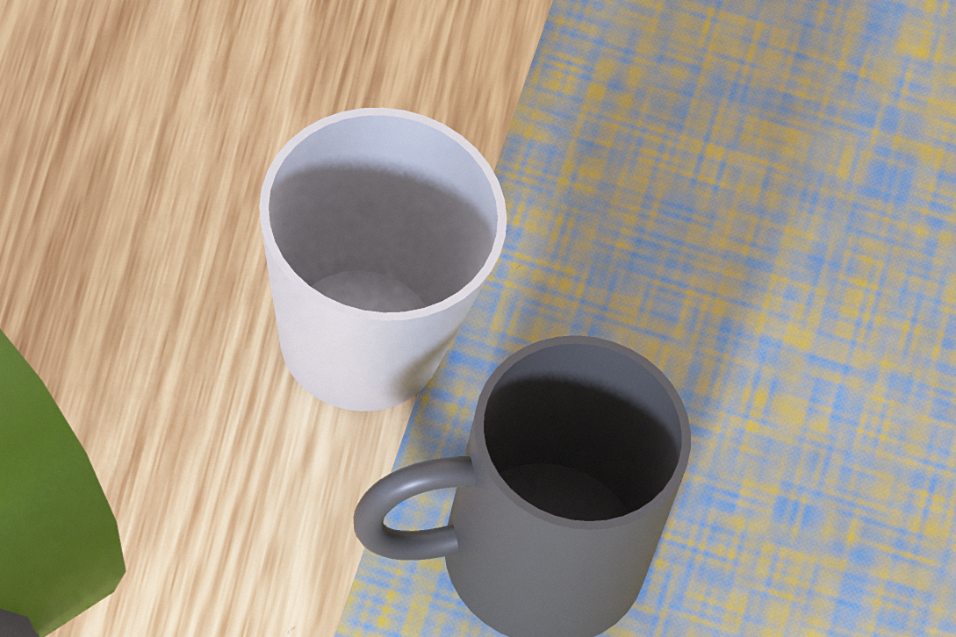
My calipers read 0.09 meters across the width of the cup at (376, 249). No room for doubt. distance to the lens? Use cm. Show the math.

Physical span ≈ 9.0 cm (given)
Opposite edges: (261, 194), (468, 310)
Span in pixels = √((468 − 261)² + (310 − 194)²) = 237 px
Focal length ≈ 3470 px
Depth = focal length × physical span ÷ span in pixels = 3470 × 9.0 ÷ 237 = 131.8 cm
